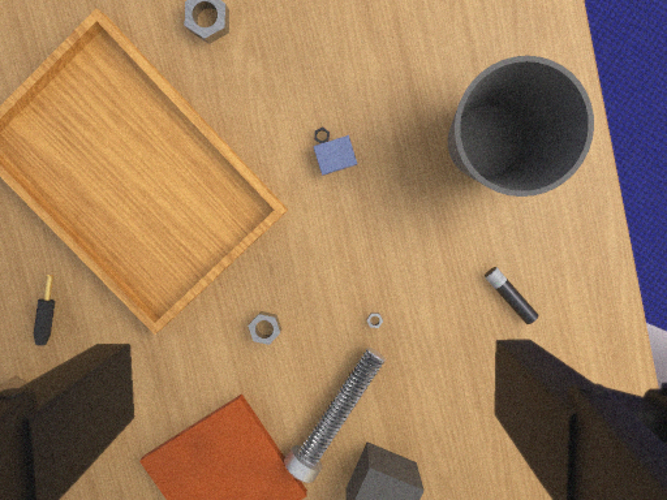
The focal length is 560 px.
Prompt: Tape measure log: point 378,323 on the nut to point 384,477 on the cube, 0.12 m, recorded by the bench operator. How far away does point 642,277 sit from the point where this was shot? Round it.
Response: 1.57 m

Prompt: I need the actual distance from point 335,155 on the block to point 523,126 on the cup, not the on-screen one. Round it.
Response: 0.15 m

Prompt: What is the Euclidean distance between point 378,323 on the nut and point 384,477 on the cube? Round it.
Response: 0.12 m

